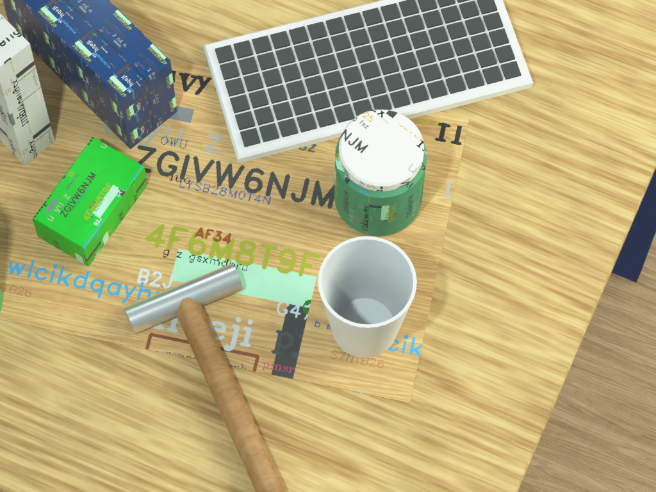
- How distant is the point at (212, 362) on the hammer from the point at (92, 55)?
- They're about 0.31m apart.
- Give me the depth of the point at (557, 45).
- The depth is 2.13m.
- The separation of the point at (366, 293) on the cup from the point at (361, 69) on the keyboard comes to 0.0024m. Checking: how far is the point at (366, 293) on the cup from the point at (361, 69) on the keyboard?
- 0.0024m can't be right. It looks like about 0.24m.
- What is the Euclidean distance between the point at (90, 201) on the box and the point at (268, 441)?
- roughly 0.28m
